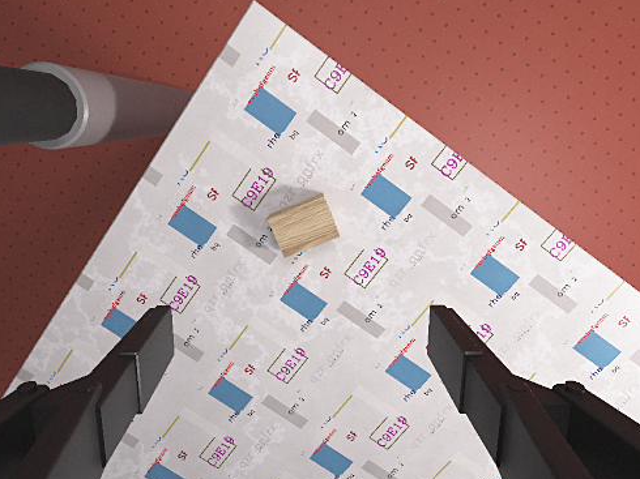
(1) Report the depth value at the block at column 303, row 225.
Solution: About 46.4 centimetres.
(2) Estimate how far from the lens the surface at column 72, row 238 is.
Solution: About 114.6 centimetres.
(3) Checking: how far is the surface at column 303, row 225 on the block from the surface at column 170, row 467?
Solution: About 38.4 centimetres.
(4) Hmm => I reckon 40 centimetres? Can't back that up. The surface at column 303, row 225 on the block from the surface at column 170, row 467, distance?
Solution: About 38.4 centimetres.
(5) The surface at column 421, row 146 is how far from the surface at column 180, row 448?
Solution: About 48.4 centimetres.
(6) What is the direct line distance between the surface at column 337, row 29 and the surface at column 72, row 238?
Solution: About 88.1 centimetres.
